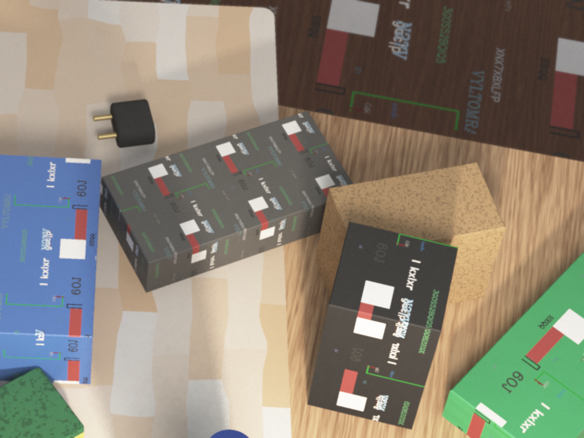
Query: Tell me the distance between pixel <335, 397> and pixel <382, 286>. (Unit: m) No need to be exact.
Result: 0.1
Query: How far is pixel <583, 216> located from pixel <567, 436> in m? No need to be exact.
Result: 0.2
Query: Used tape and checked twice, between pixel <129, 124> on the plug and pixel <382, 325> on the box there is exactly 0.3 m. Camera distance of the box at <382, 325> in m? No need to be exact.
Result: 1.3
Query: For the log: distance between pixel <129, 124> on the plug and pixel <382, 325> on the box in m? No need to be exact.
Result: 0.3
